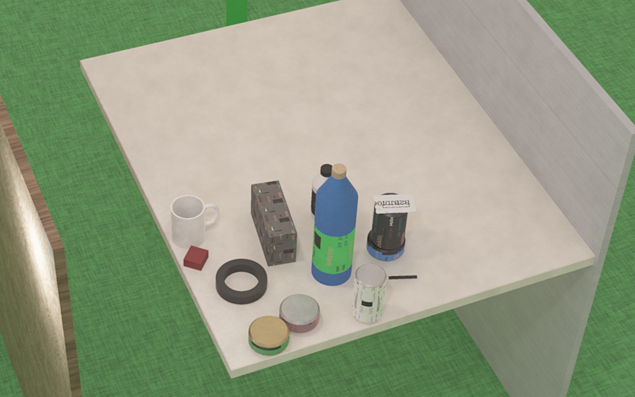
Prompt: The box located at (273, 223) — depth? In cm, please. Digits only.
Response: 302

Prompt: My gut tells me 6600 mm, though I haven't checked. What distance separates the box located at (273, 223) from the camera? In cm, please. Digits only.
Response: 302

